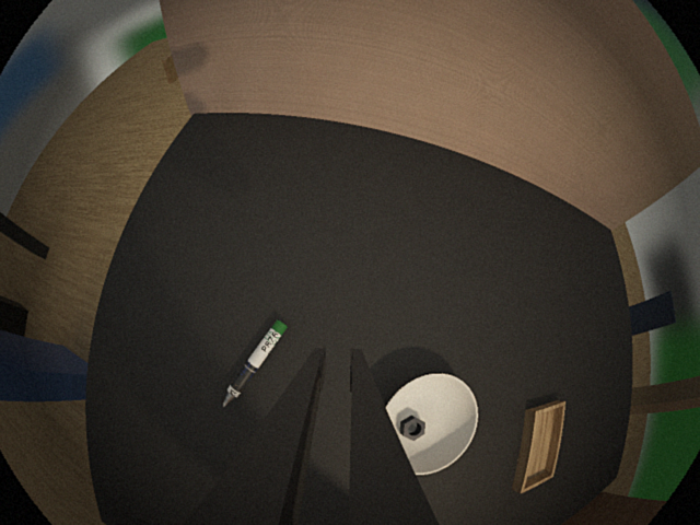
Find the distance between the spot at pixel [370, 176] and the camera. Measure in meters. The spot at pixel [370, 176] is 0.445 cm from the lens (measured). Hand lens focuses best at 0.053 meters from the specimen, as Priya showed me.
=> It looks closer to 0.445 meters, so I'd double-check that 0.445 cm.
